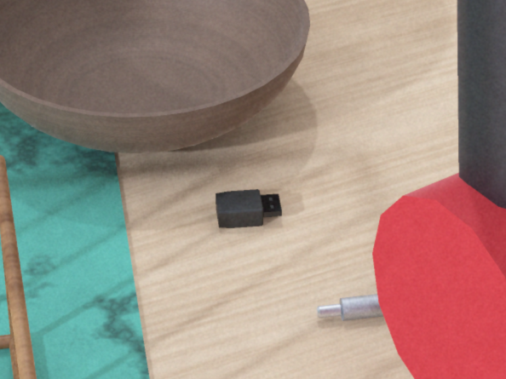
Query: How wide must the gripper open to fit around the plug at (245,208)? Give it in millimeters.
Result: 18 mm
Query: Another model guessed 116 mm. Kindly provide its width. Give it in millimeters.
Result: 18 mm
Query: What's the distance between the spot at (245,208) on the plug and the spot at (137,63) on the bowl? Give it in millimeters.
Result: 143 mm
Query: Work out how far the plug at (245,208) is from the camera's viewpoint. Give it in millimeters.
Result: 1042 mm
